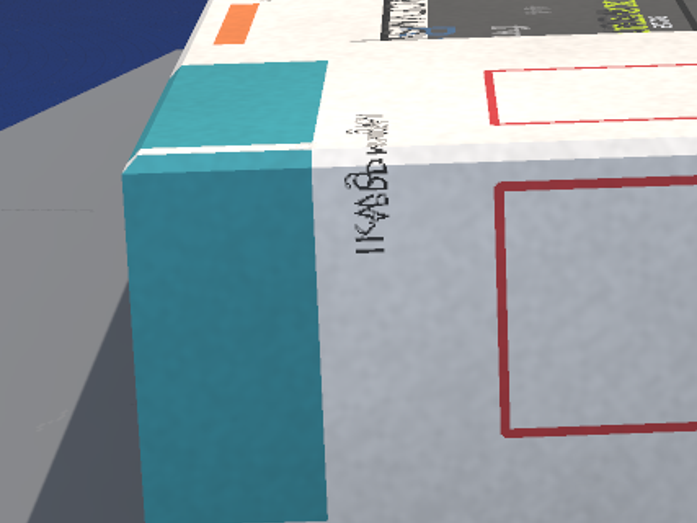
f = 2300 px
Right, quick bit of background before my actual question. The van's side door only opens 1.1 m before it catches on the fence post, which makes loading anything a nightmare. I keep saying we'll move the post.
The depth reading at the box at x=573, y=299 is 0.12 m.
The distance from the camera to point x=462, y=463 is 0.12 m.
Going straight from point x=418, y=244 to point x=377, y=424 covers 0.01 m.
